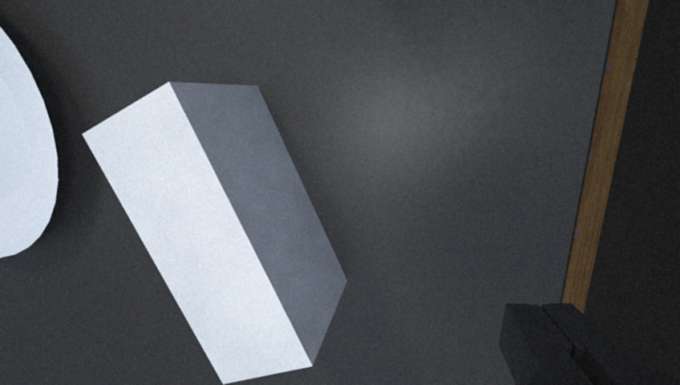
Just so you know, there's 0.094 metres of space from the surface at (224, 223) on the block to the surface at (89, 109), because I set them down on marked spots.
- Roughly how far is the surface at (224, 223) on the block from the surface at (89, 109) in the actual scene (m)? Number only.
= 0.094
